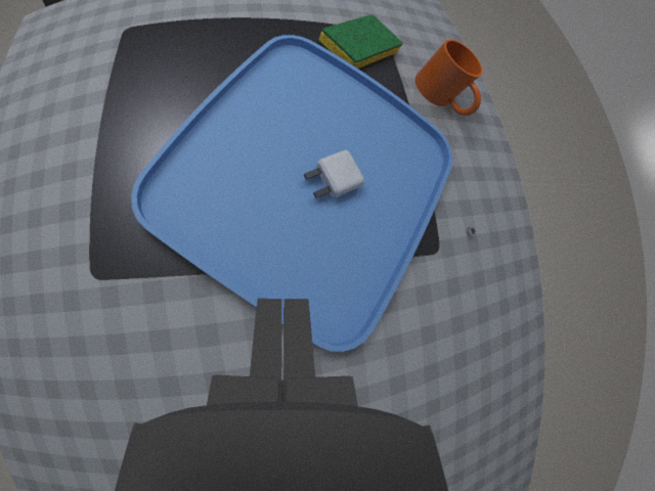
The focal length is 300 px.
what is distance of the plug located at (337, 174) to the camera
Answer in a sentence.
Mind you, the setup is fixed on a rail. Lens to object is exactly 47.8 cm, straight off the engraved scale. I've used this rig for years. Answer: I'll go with the given 47.8 cm.
